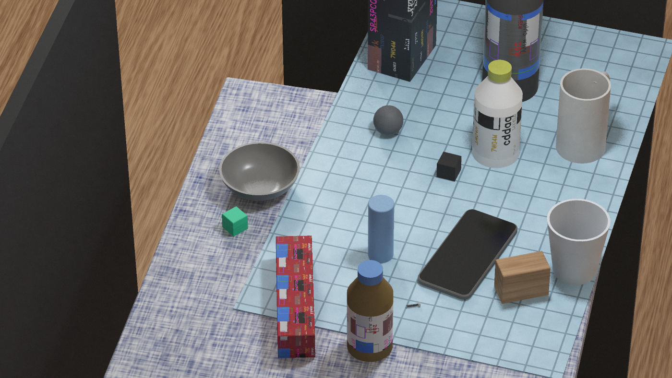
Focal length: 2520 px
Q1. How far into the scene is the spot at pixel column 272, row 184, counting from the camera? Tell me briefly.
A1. It's about 3.25 m away.

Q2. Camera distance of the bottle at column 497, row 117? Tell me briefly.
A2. The camera is 3.23 m from the bottle at column 497, row 117.

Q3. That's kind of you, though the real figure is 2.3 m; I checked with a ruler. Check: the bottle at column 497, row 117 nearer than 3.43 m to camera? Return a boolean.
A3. true

